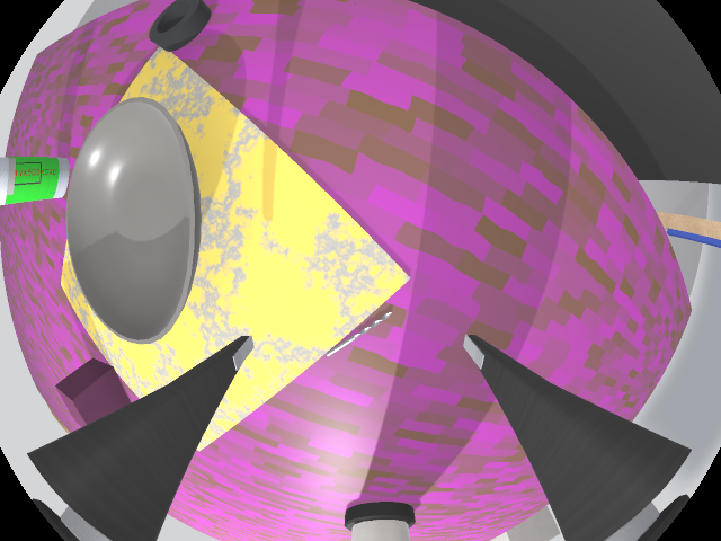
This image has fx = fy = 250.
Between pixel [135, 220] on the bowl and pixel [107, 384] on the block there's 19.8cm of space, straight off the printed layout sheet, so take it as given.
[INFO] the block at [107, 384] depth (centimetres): 14.9
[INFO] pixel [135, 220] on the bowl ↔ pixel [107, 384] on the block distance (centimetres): 19.8
